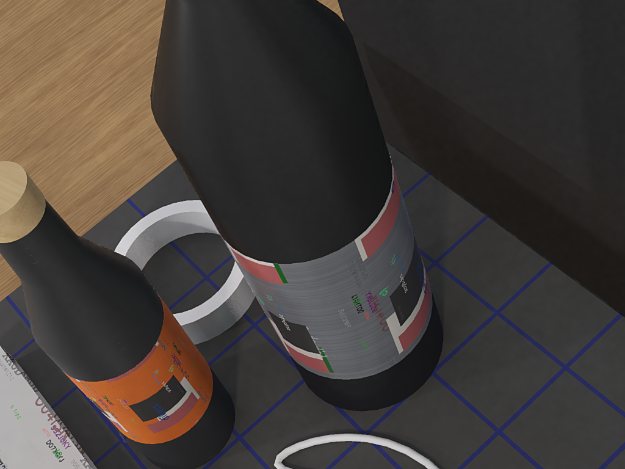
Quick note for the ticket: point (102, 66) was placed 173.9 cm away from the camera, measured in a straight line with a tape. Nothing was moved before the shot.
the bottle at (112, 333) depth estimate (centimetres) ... 48.7
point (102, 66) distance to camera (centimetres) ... 173.9
